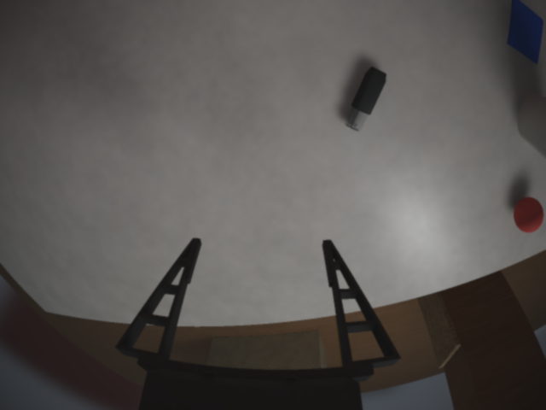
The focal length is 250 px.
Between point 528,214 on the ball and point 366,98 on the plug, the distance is 0.238 m.
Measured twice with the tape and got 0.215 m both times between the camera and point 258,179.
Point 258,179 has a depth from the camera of 0.215 m.
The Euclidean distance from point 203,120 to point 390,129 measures 0.148 m.
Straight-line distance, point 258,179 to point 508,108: 0.252 m.
